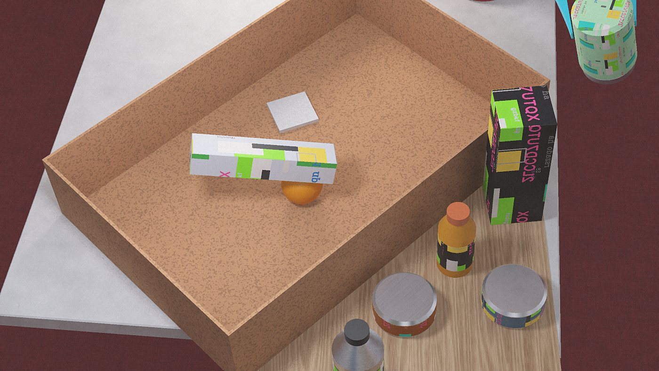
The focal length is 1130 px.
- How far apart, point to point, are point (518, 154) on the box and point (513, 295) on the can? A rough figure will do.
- 19 cm
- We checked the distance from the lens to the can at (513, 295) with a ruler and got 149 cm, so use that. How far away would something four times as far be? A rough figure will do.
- 596 cm
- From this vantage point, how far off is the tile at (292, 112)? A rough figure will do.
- 176 cm
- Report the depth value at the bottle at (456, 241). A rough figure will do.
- 149 cm
